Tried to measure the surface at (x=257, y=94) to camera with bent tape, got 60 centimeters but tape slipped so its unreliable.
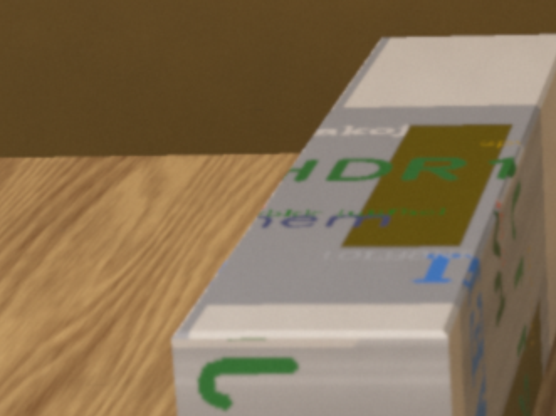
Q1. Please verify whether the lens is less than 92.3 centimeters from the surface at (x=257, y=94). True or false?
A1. True.

